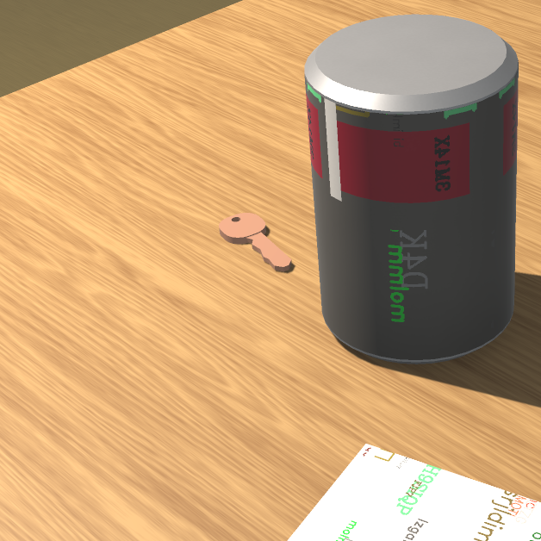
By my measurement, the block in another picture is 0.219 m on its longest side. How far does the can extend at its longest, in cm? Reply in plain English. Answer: The overall length of the can works out to 12.6 cm.
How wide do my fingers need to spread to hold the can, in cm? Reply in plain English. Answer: The true width of the can is 7.1 cm.
